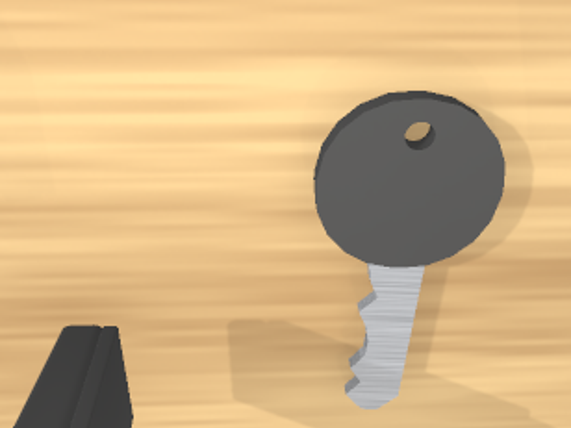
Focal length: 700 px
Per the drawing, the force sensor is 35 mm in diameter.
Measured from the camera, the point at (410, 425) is 120 mm away.
